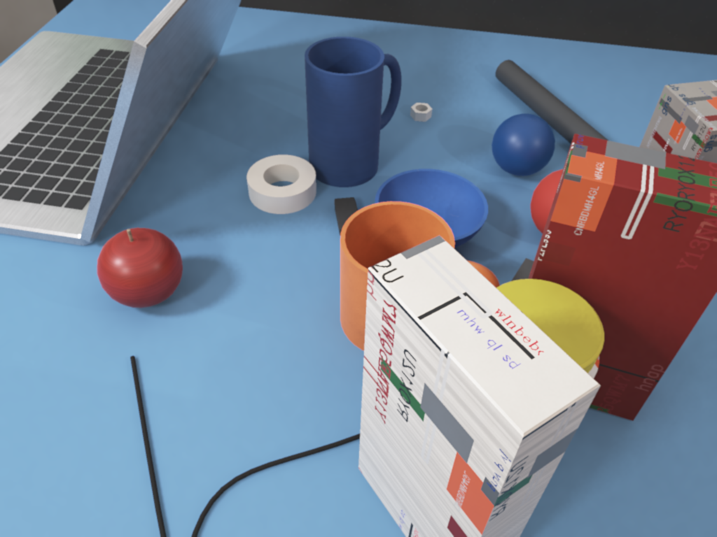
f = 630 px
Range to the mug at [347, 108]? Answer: about 52.2 cm
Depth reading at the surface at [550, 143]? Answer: about 56.5 cm
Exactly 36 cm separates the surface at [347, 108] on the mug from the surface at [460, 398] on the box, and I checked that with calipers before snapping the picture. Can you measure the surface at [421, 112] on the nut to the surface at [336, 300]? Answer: about 27.8 cm
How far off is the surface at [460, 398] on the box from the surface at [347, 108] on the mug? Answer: 36 cm
